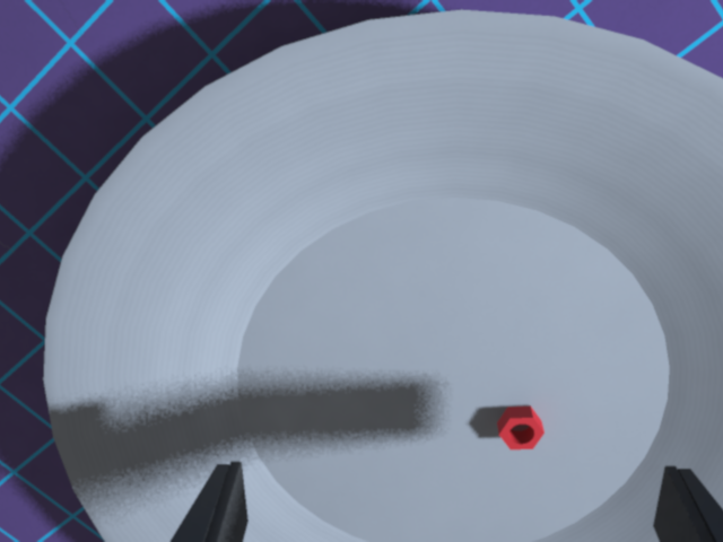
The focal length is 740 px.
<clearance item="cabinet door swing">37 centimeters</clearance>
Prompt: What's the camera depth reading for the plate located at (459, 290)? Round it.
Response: 17 centimeters

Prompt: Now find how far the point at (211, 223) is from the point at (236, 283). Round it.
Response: 2 centimeters

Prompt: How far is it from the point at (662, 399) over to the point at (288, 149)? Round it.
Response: 11 centimeters

